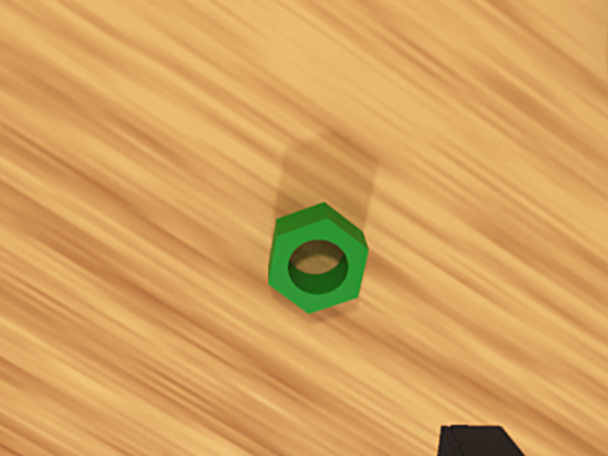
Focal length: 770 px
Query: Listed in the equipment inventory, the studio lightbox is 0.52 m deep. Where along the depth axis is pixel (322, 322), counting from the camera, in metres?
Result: 0.297 m or so.
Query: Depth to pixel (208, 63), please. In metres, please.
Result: Maybe 0.258 m.
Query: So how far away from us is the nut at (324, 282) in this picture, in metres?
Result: 0.281 m from the camera.
